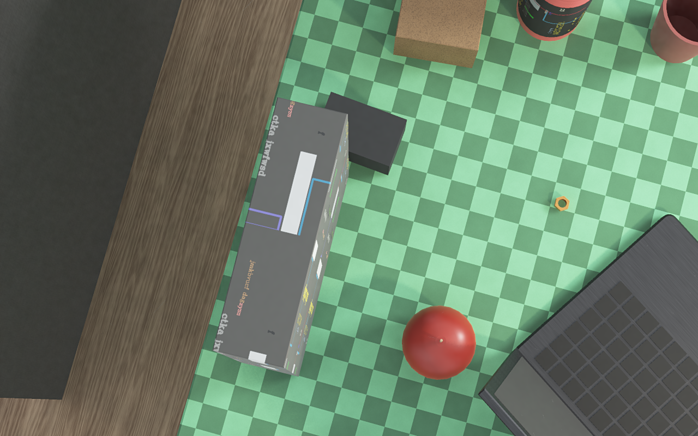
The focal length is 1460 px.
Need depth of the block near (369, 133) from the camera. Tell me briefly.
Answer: Estimated at 1367 mm.
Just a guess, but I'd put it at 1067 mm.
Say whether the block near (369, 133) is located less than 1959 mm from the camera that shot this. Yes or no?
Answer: yes
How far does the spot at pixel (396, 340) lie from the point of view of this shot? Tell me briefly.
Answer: 1395 mm.
